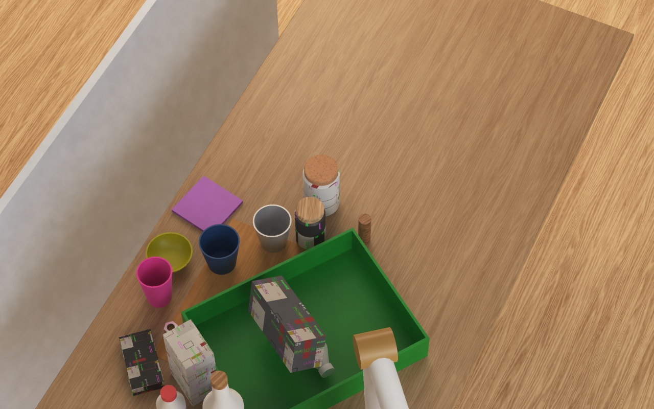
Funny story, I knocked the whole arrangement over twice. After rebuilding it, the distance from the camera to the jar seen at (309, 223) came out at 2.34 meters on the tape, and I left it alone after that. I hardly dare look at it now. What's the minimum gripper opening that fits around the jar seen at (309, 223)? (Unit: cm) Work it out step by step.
Distance: about 234.0 cm, as given
Opposite edges: (295, 224), (325, 223)
Apparent span = sqrt((325 - 295)^2 + (224 - 223)^2) = 30 px
Focal length: about 1440 px
Actual span = distance * apparent span / focal length = 234.0 * 30 / 1440 = 4.9 cm
